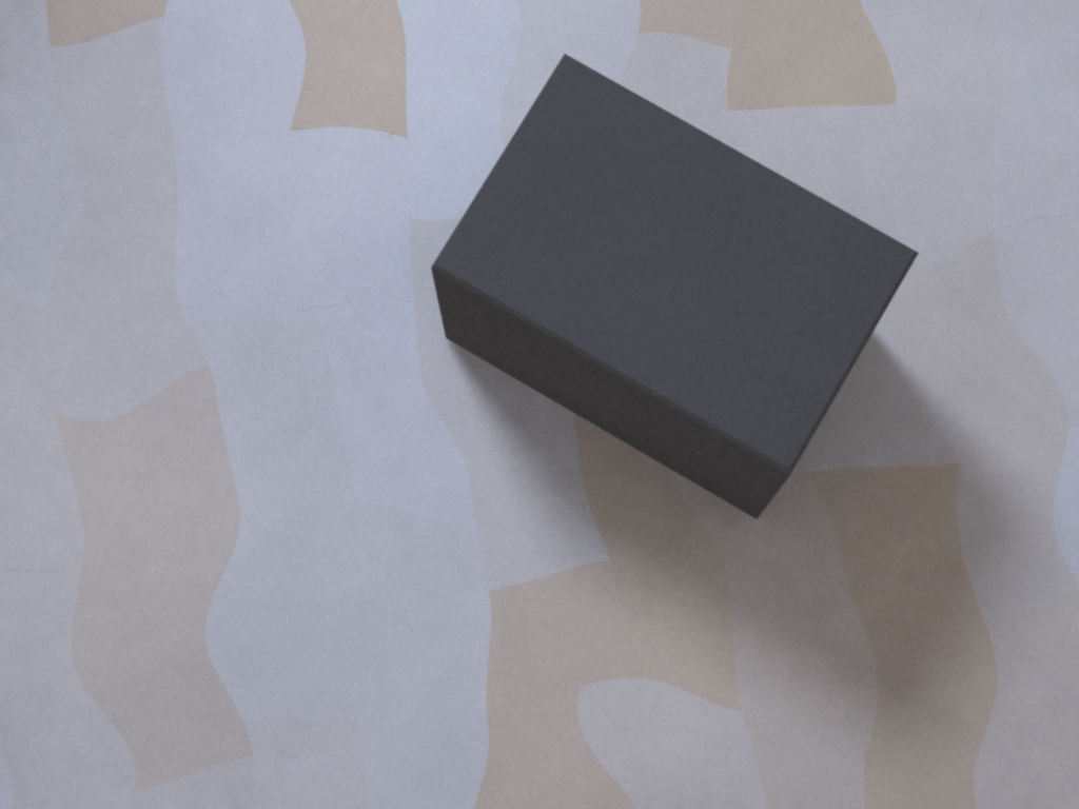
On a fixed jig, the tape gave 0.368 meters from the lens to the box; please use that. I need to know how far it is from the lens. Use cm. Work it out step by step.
Depth ≈ 36.8 cm (as stated)
There's nothing to calculate: the depth is 36.8 cm.
